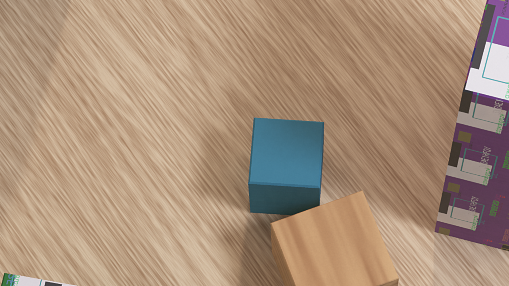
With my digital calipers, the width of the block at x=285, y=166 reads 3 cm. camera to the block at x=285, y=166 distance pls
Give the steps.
True span = 3.0 cm, as given
Opposite edges: (250, 164), (322, 169)
Span in pixels = √((322 − 250)² + (169 − 164)²) = 72 px
Focal length ≈ 1900 px
Distance = focal length × true span ÷ span in pixels = 1900 × 3.0 ÷ 72 = 79.2 cm
